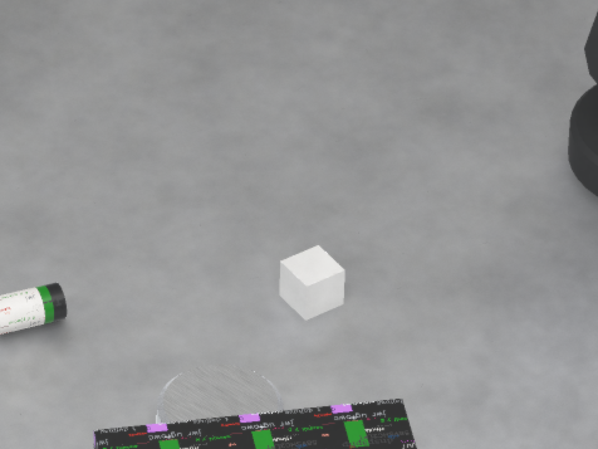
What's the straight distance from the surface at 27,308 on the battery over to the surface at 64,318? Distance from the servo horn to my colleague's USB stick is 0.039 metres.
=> About 0.03 metres.
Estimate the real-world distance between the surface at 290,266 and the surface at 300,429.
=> About 0.21 metres.
